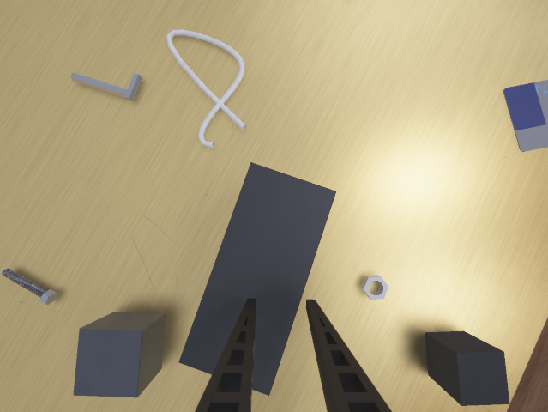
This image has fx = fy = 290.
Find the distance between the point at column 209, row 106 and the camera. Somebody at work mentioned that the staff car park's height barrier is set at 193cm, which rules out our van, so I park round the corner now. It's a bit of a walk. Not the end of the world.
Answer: 23.6cm
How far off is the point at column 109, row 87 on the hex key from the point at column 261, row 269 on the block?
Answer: 19.4cm
